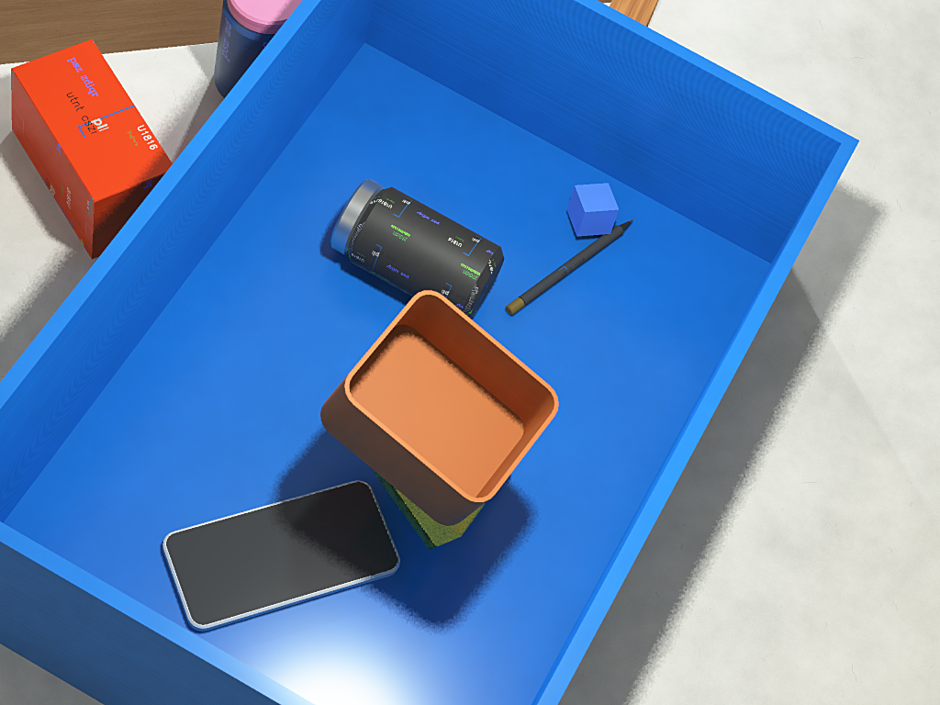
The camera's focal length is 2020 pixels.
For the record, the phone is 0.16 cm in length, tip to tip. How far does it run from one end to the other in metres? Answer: It looks closer to 0.16 metres, so I'd double-check that 0.16 cm.
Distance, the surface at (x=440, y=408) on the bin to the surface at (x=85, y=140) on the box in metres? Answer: 0.33 metres.
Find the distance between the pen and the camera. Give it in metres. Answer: 1.58 metres.
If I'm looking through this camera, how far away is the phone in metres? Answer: 1.41 metres.
